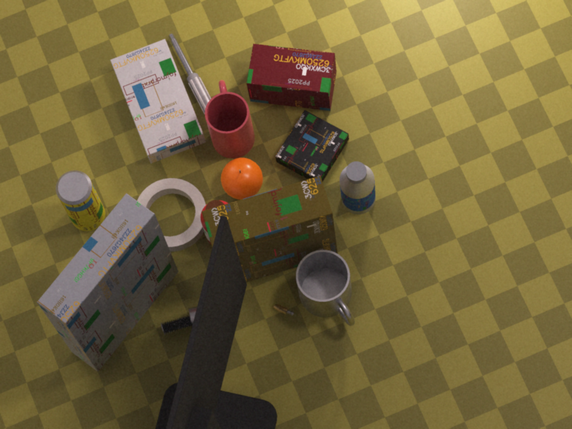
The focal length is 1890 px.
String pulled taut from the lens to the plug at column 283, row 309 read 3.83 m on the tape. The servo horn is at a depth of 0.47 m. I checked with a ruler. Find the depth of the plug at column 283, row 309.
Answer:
3.83 m
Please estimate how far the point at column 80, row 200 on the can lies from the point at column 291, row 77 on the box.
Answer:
0.51 m
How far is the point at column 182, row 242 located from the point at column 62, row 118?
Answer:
0.39 m
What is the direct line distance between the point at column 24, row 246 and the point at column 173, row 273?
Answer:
0.32 m
